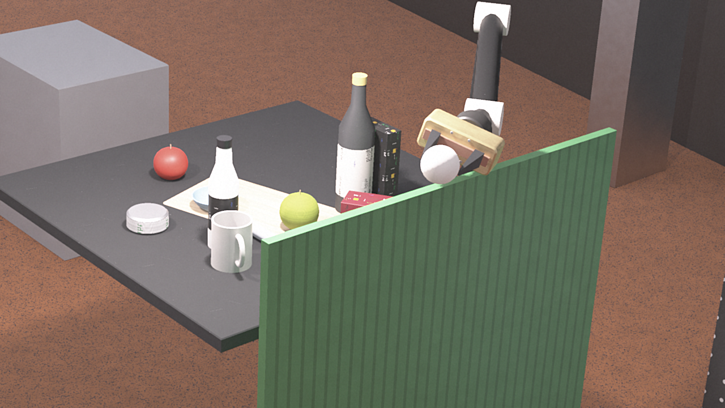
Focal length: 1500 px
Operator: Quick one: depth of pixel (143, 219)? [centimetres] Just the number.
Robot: 301
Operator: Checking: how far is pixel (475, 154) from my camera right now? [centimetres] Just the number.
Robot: 262
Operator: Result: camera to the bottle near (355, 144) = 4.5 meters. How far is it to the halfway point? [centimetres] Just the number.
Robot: 225
